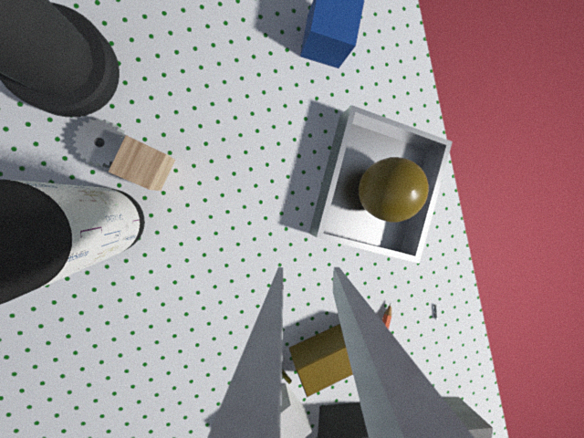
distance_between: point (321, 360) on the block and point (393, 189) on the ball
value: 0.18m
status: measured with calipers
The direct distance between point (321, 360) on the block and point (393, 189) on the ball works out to 0.18m.
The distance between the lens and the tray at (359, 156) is 0.3m.
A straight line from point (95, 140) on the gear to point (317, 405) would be 0.36m long.
